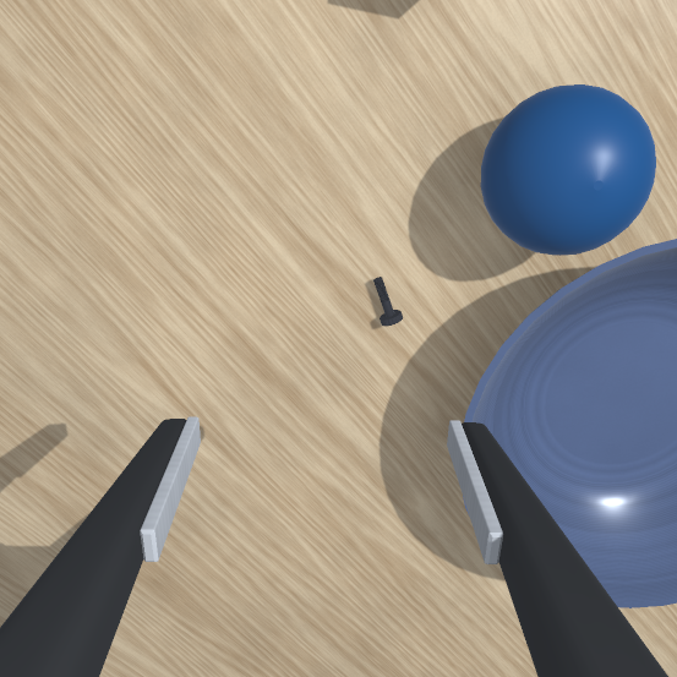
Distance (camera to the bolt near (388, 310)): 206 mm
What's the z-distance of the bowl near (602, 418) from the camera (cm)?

22.7 cm.

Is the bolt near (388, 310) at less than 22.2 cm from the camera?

yes

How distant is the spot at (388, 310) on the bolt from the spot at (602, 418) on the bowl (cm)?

Straight line: 9.4 cm.

